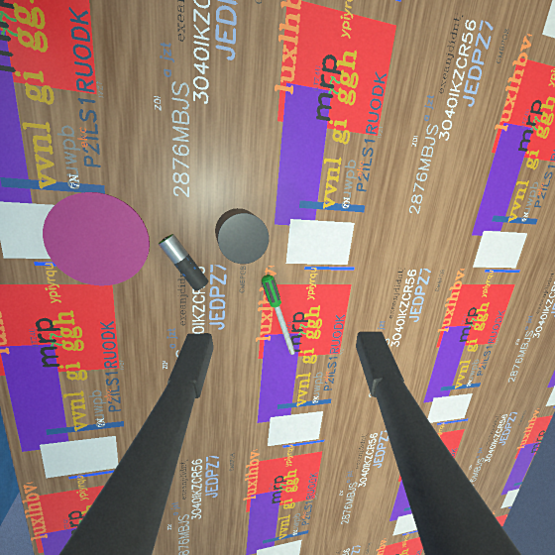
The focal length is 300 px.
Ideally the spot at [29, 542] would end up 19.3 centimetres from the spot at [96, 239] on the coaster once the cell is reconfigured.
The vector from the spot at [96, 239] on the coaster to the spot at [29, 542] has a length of 174.1 centimetres.
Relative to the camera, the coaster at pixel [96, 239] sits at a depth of 33.3 centimetres.
